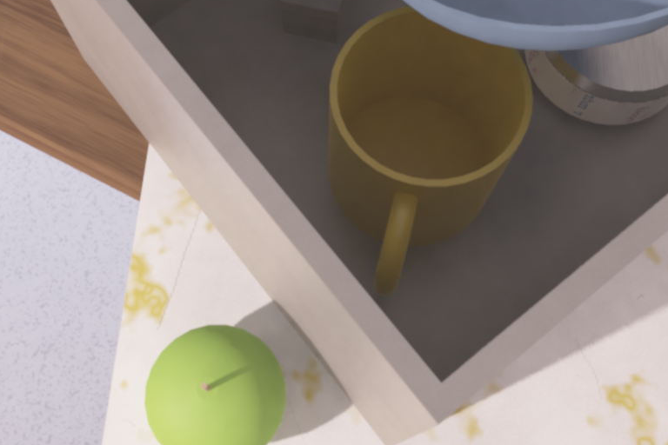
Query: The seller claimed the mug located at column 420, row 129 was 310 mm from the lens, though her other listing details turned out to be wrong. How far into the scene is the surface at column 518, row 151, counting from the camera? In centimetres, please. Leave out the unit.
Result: 41.4
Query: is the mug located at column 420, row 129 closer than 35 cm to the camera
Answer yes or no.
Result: no
